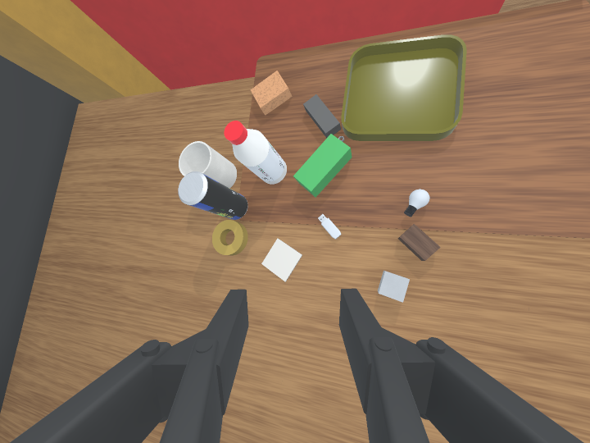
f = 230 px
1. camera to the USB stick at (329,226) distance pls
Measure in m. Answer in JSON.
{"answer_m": 0.409}
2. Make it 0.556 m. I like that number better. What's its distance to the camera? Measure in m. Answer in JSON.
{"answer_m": 0.409}
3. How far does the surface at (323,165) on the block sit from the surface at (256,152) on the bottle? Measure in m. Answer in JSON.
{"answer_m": 0.115}
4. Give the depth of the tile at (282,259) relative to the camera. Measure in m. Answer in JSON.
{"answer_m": 0.428}
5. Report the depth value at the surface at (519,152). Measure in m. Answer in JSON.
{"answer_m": 0.353}
